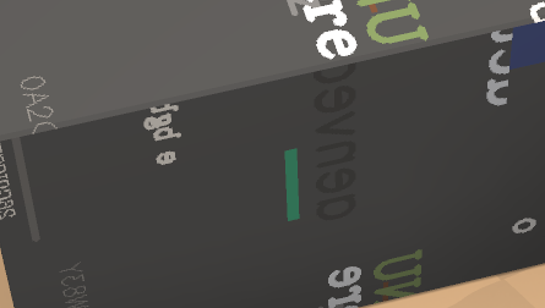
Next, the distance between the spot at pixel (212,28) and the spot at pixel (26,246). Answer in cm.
5.8
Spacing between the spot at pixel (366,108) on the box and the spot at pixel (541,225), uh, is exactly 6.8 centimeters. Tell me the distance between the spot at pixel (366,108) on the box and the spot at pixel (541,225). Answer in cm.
6.8
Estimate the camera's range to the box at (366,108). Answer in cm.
42.8
